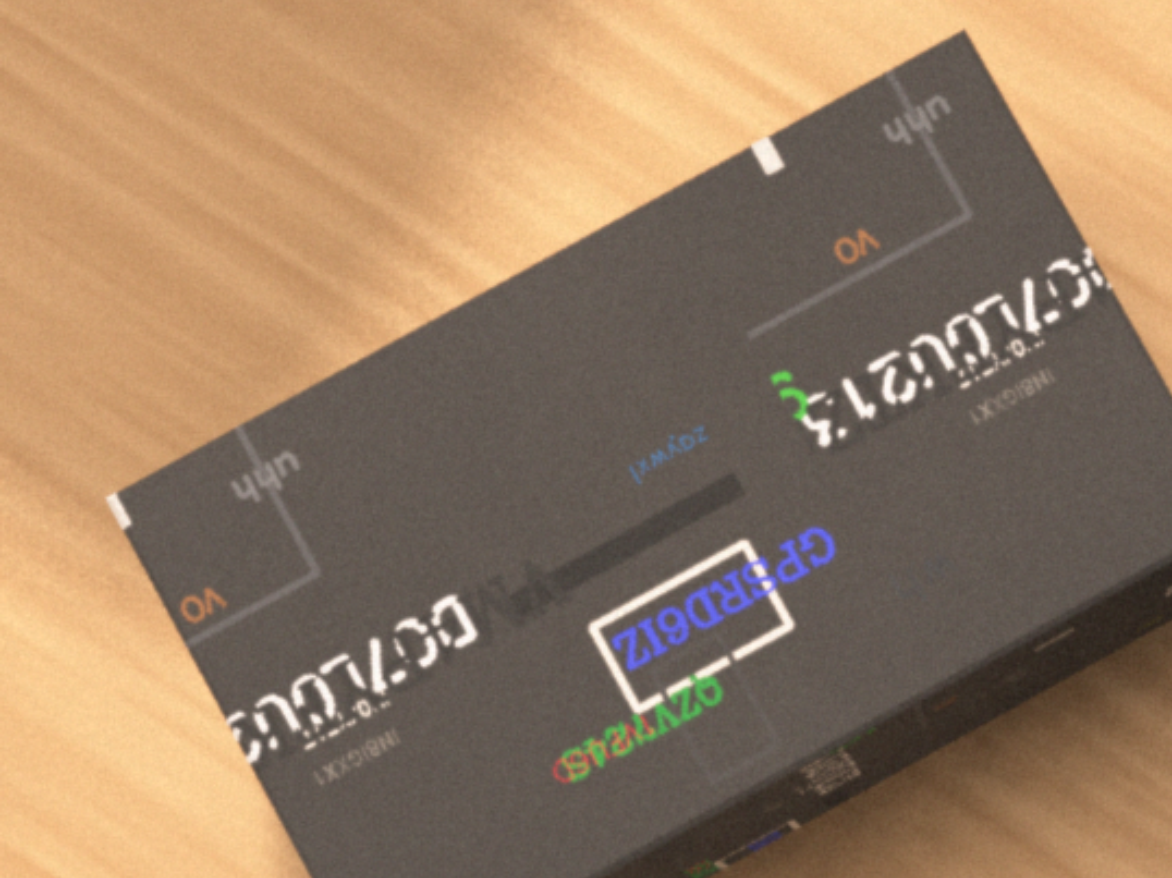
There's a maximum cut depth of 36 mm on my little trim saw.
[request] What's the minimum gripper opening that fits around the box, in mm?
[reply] 115 mm
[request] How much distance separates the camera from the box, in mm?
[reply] 437 mm
